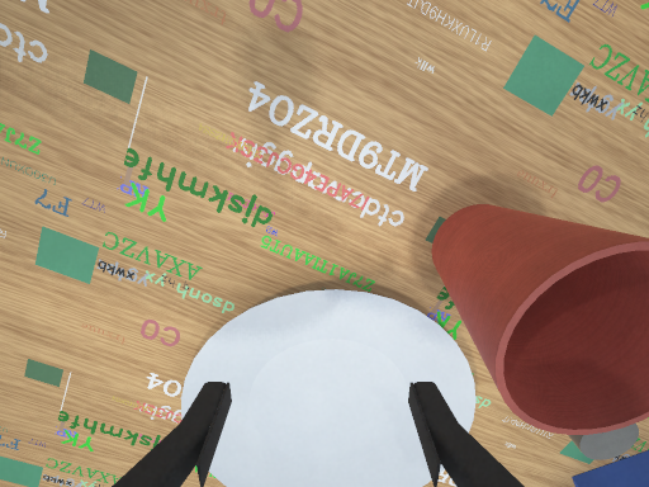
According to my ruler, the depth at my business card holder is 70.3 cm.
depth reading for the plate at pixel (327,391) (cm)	25.3
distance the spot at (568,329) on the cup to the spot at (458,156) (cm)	11.2
